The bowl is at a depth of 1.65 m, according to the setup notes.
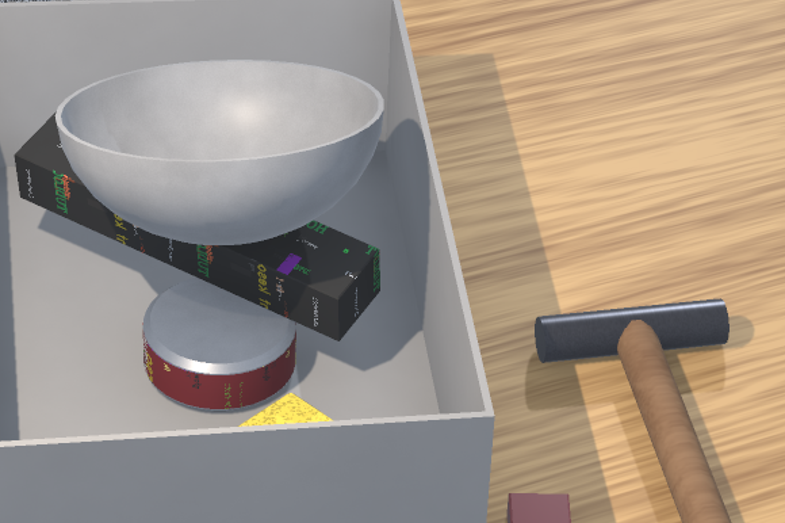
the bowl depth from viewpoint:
1.65 m
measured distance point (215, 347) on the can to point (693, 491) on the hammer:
0.28 m
